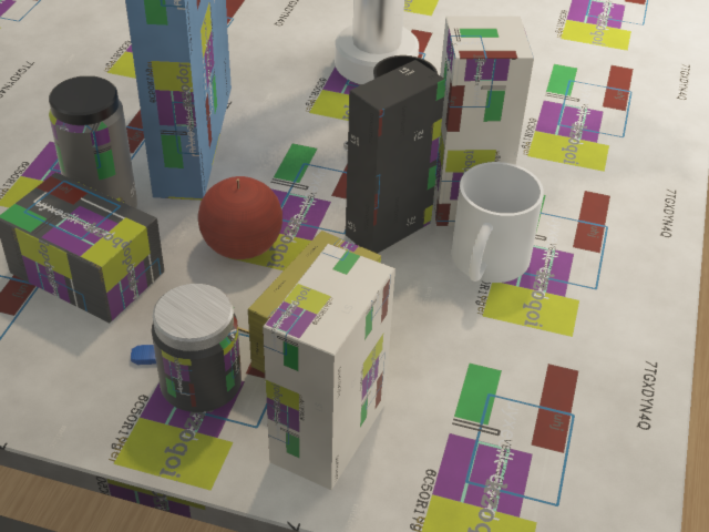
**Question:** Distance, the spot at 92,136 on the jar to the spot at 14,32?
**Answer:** 0.428 m.

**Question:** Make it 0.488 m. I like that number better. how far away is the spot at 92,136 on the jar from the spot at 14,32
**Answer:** 0.428 m.

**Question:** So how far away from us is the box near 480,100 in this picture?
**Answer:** 0.97 m.

